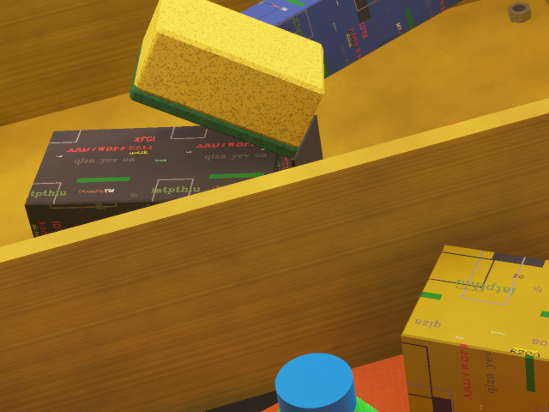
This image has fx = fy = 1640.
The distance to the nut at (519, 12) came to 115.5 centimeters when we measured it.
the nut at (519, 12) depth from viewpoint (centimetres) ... 115.5
